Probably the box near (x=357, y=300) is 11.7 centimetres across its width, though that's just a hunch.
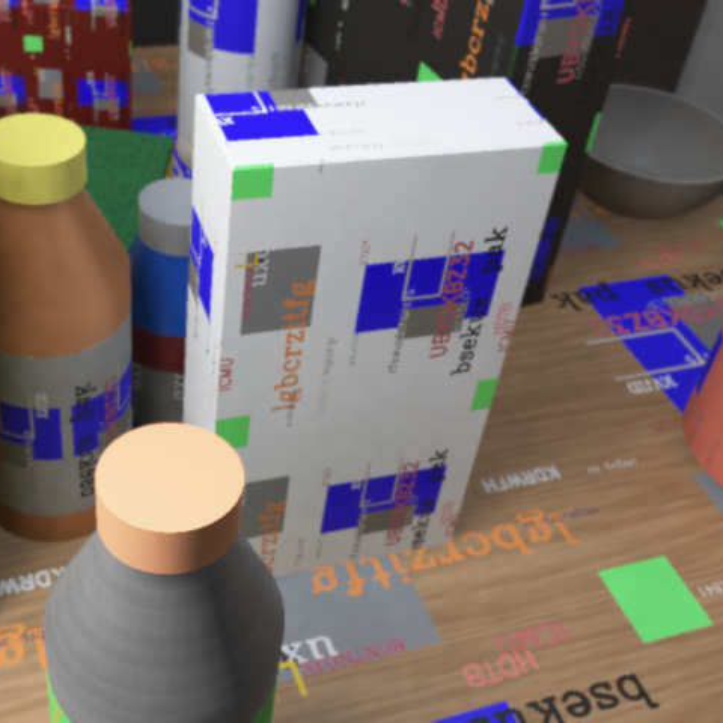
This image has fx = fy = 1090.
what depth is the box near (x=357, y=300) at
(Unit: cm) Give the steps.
Physical size ≈ 10.3 cm
Opposite edges: (187, 319), (510, 332)
Size in pixels = √((510 - 187)² + (332 - 319)²) = 323 px
Distance from the camera = focal length × physical size / size in pixels = 1090 × 10.3 / 323 = 34.8 cm
